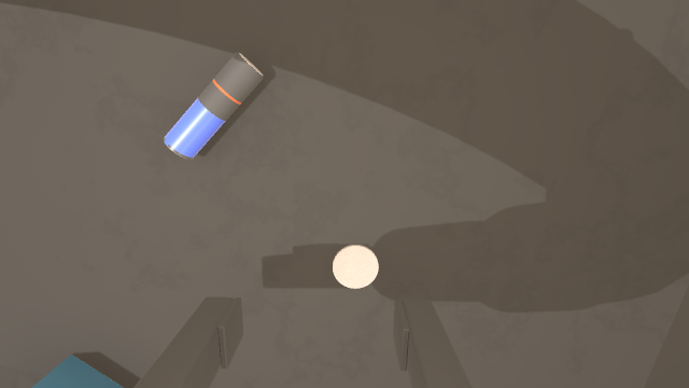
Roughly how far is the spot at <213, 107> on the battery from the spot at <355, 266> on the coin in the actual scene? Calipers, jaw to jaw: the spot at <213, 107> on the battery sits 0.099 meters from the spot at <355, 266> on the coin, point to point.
0.099 meters

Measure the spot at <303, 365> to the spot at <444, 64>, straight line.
0.171 meters

